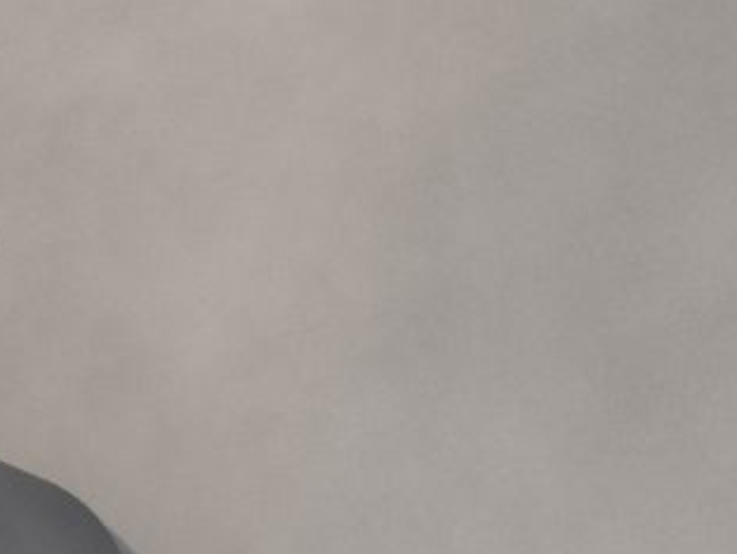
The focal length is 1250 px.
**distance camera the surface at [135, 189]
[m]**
about 0.234 m

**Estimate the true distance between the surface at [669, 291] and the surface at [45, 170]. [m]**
about 0.122 m

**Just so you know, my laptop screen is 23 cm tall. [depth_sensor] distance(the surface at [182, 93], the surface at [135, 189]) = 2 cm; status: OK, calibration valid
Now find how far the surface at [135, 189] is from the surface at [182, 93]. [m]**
0.02 m

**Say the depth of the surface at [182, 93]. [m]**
about 0.233 m

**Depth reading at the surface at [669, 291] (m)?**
about 0.191 m

